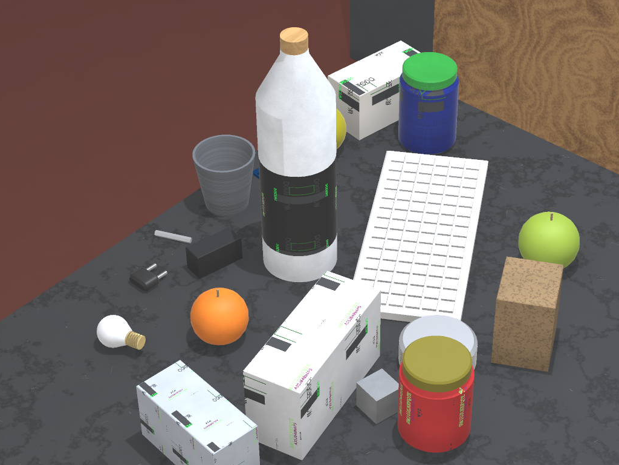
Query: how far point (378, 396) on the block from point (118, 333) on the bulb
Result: 0.3 m
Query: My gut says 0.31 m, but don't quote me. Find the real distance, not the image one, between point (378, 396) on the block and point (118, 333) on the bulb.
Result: 0.3 m
